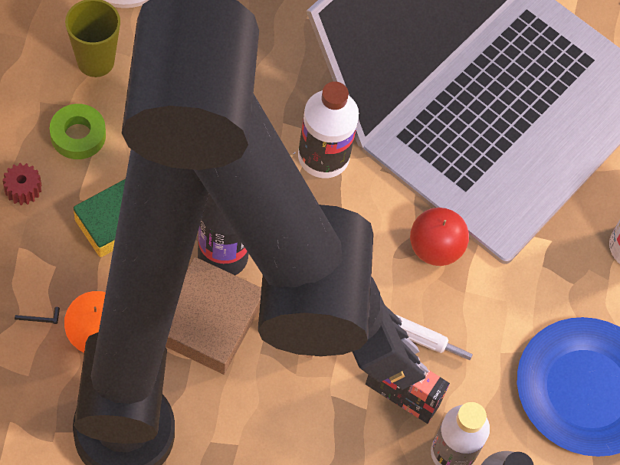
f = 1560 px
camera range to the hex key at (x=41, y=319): 1.78m
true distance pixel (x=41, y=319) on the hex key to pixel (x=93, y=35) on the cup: 0.38m
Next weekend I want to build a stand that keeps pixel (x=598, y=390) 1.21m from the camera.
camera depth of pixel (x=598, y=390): 1.8m
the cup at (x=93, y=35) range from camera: 1.94m
